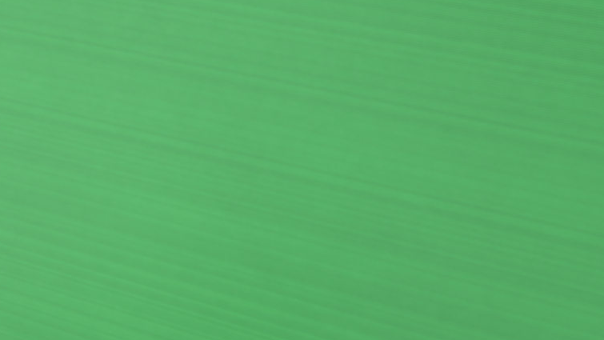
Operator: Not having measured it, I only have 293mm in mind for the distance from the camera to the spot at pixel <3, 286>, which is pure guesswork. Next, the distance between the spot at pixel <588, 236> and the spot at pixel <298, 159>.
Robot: Taking depth into account, the spot at pixel <588, 236> and the spot at pixel <298, 159> are 50mm apart.
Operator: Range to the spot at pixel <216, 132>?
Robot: Seen from the camera, the spot at pixel <216, 132> lies at a depth of 170mm.
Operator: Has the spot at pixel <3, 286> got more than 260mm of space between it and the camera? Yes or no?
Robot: No
